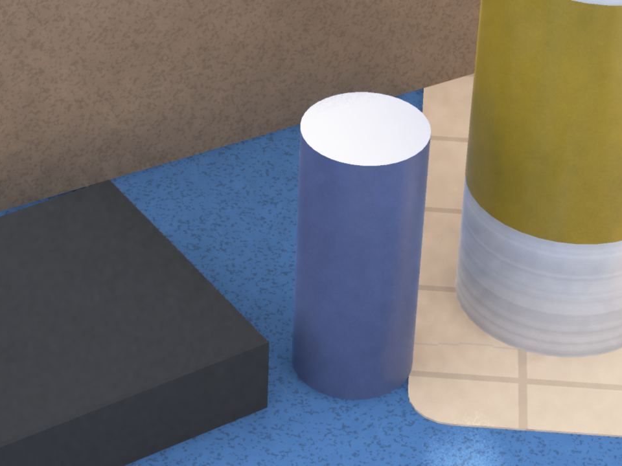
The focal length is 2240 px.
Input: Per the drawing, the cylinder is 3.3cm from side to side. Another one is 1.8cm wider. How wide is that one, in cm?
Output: 5.1
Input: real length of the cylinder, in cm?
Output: 8.5
